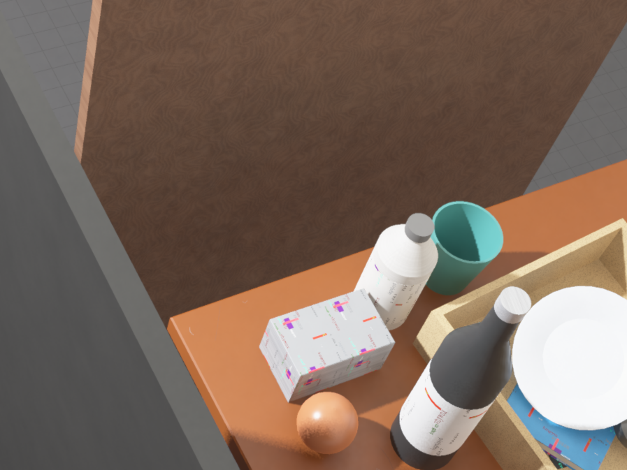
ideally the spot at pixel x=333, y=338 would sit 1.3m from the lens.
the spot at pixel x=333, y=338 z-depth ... 1.46m
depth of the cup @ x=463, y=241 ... 1.61m
